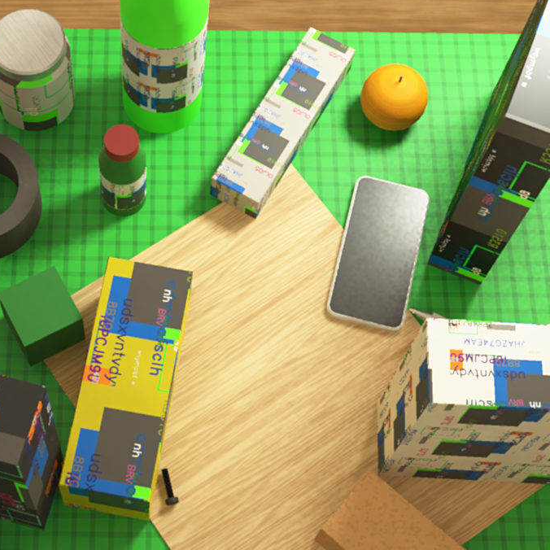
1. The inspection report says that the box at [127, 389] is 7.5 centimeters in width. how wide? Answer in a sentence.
The span of the box at [127, 389] from edge to edge is 7.5 centimeters.
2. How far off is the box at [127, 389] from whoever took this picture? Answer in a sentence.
The range from the camera to the box at [127, 389] is 103.9 centimeters.
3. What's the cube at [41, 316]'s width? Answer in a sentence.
The width across the cube at [41, 316] works out to 5.8 centimeters.
